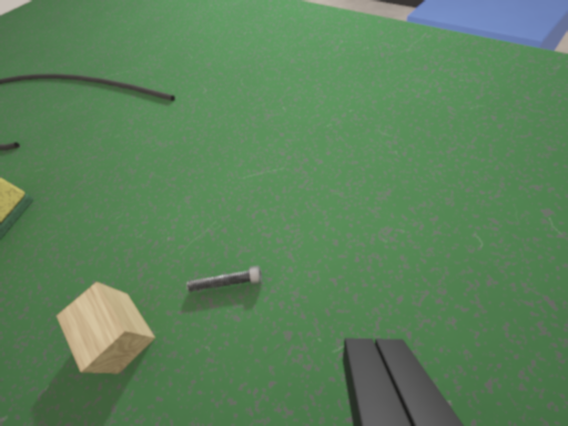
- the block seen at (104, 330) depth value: 12 centimeters
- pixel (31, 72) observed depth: 33 centimeters
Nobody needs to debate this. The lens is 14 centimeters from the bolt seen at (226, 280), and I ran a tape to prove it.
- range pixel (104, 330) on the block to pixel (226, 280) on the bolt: 6 centimeters
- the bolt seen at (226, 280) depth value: 14 centimeters
